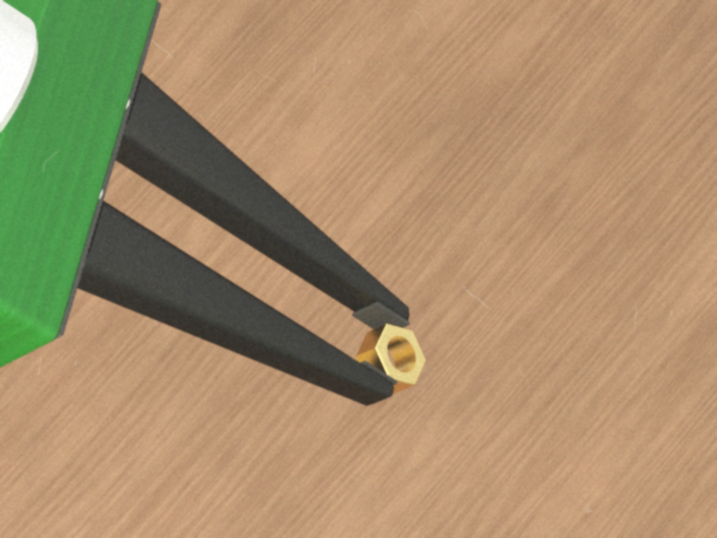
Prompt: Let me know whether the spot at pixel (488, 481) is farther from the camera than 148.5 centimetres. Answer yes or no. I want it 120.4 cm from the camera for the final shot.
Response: no

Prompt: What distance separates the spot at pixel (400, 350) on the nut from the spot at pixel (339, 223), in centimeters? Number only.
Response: 20.4

